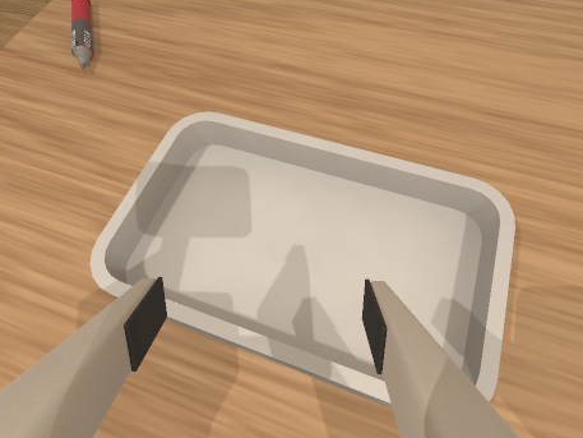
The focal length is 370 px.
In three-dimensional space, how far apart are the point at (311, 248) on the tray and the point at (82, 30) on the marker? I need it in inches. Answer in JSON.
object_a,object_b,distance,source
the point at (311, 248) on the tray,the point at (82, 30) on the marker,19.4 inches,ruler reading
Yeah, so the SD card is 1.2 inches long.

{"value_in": 19.4}

